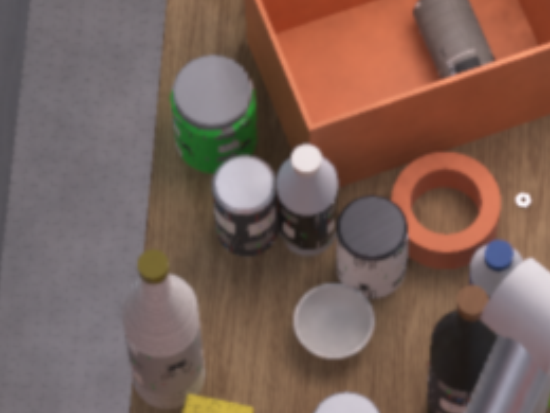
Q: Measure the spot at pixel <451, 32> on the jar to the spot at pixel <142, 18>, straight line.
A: 117 centimeters
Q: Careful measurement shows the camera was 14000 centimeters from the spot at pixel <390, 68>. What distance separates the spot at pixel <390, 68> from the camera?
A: I think there's been a mix-up: it looks like 349 centimeters, not 14000 centimeters.
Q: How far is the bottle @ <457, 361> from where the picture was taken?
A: 314 centimeters
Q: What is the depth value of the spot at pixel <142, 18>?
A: 455 centimeters
